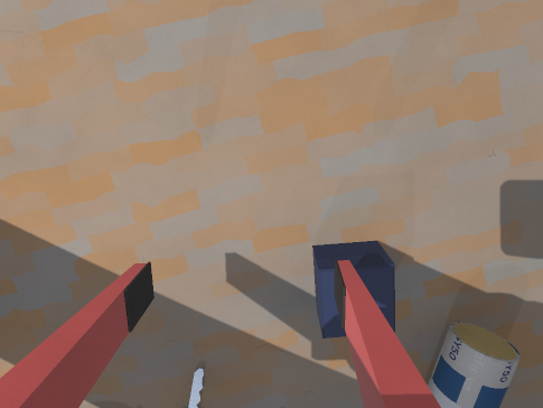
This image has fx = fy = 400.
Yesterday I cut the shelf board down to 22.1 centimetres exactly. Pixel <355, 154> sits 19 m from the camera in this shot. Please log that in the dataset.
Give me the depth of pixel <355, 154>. I think there's been a mix-up: it looks like 18.8 centimetres, not 19 m.
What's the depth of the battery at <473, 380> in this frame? Roughly 18.1 centimetres
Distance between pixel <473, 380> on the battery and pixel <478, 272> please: Roughly 5.2 centimetres
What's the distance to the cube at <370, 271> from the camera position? Roughly 16.8 centimetres
